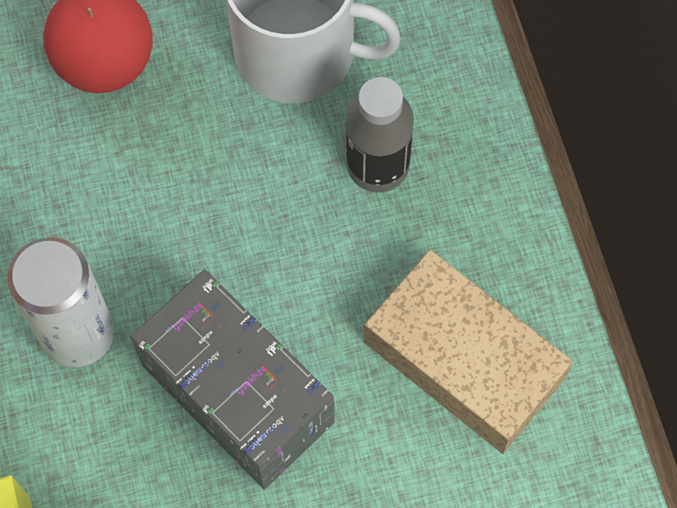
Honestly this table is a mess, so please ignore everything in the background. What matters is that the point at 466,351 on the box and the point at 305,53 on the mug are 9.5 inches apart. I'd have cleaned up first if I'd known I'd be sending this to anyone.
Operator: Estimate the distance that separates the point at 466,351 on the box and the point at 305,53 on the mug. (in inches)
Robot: 9.5
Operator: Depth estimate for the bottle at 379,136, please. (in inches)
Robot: 47.4
